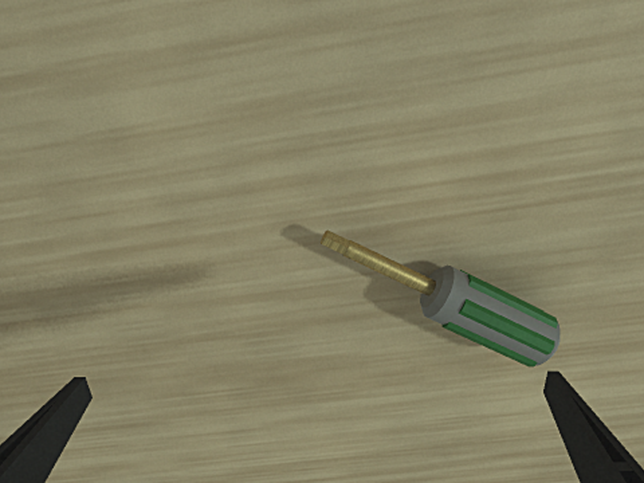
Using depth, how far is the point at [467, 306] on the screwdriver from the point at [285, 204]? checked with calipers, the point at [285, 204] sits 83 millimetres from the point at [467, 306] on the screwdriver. 83 millimetres
